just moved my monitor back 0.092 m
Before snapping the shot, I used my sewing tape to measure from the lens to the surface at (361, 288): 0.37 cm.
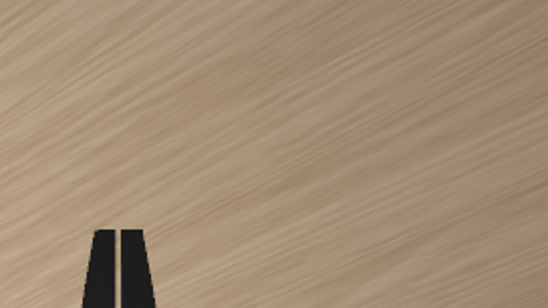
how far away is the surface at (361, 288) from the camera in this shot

That 0.37 cm doesn't fit this picture. I'd estimate 0.372 m.

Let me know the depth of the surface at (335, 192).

0.33 m

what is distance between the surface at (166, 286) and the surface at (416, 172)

0.115 m

